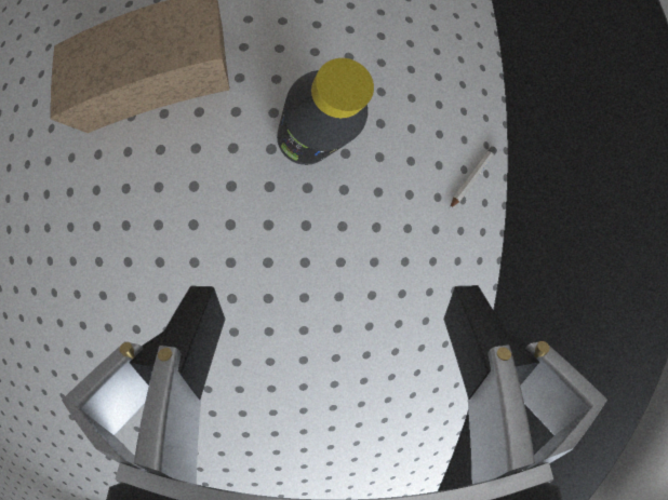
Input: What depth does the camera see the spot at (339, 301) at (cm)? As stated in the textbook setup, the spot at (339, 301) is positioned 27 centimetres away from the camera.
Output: 27 centimetres
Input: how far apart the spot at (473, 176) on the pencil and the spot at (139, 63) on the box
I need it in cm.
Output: about 30.7 centimetres
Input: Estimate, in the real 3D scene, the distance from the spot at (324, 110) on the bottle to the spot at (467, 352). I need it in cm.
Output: about 11.8 centimetres
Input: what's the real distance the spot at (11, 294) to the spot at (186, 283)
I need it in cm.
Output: about 22.5 centimetres
